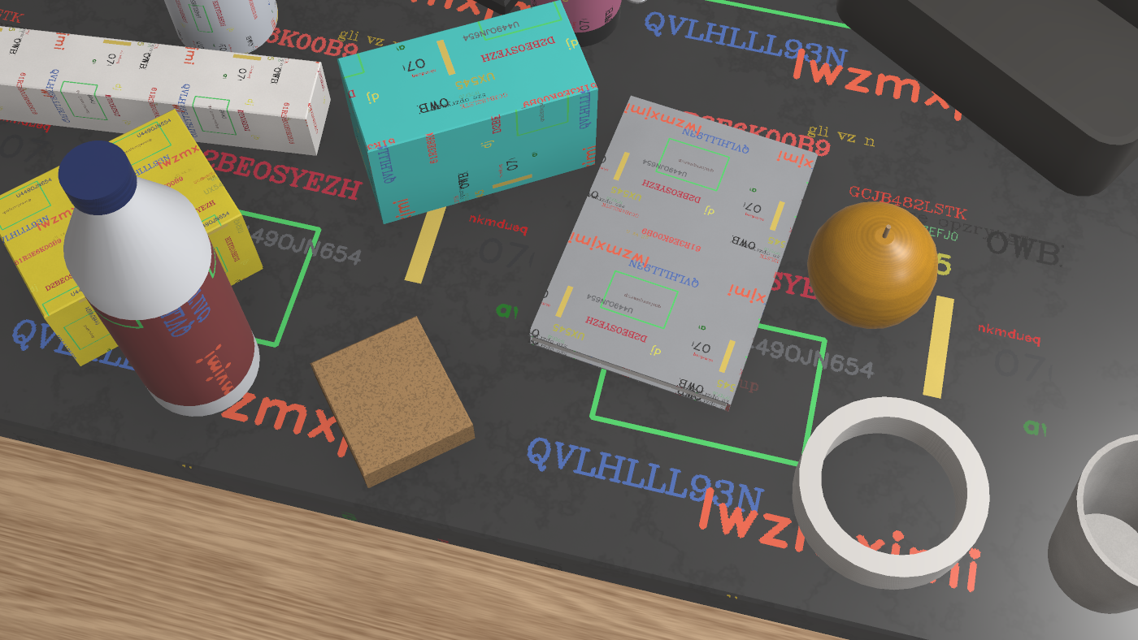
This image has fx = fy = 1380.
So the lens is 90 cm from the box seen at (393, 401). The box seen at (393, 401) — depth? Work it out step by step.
Distance = 90.0 cm (from the question)
So the depth is 90.0 cm.
